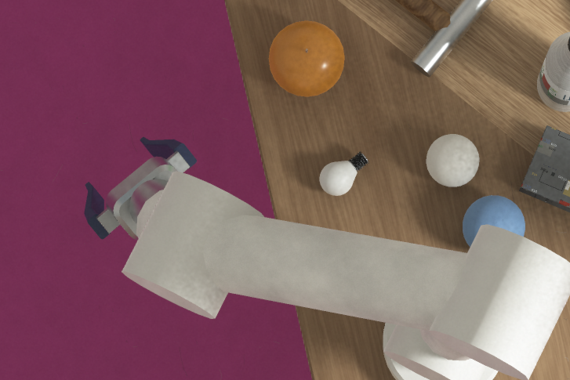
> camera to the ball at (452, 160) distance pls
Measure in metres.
The distance between the lens and the ball at (452, 160) is 3.24 meters.
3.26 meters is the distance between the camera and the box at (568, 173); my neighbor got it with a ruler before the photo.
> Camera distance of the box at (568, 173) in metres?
The box at (568, 173) is at a depth of 3.26 meters.
